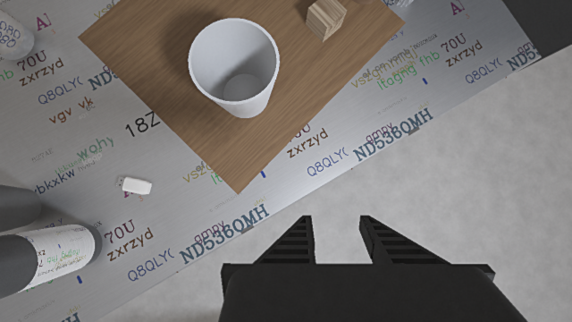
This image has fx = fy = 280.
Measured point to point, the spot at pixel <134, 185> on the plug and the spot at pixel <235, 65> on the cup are 19.9 cm apart.
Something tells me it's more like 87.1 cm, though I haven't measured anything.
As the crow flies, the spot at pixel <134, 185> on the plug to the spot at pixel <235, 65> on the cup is 19.9 cm.
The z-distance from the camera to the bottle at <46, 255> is 26.3 cm.
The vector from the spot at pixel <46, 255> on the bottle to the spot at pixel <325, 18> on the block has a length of 40.3 cm.
